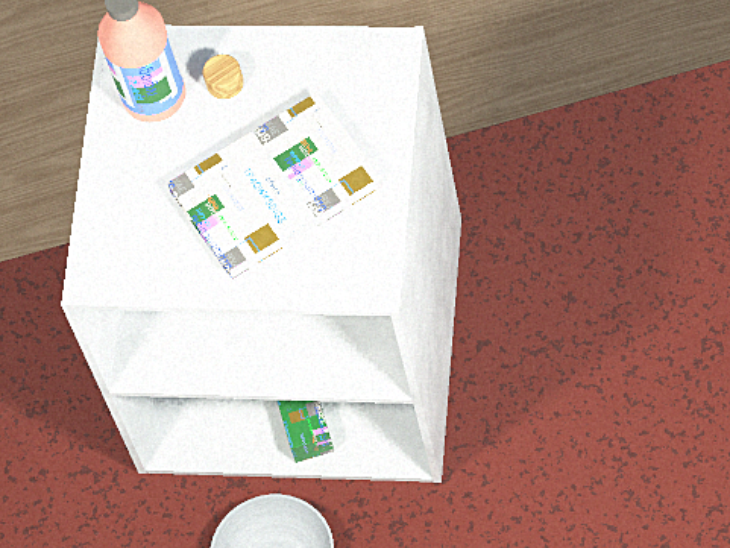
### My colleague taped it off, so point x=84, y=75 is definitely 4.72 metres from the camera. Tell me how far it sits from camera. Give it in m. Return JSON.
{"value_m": 4.72}

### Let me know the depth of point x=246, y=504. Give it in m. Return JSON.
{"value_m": 3.35}

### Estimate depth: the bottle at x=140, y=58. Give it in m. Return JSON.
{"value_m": 3.03}

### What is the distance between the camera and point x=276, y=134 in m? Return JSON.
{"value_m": 3.09}

